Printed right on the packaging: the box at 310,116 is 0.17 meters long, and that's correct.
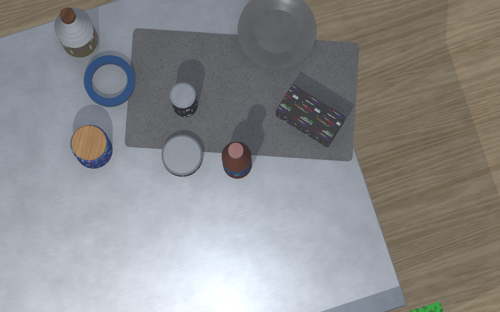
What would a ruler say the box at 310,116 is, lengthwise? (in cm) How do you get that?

Real size ≈ 17.0 cm (given)
Answer: 17.0 cm
